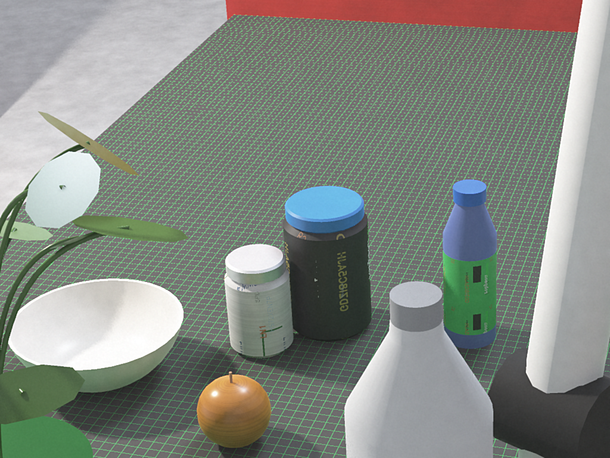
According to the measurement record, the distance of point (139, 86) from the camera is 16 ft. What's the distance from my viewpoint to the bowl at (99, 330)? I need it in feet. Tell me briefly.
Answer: Depth: 5.8 ft.
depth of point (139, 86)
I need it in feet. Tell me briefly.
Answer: 16 ft from the camera.
